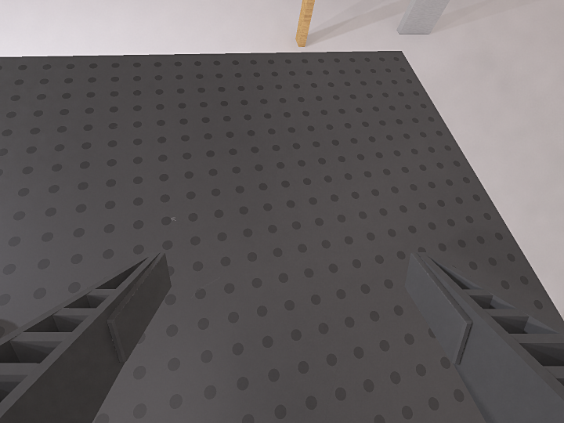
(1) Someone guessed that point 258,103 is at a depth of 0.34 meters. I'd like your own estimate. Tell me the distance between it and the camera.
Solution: Approx. 0.261 meters.
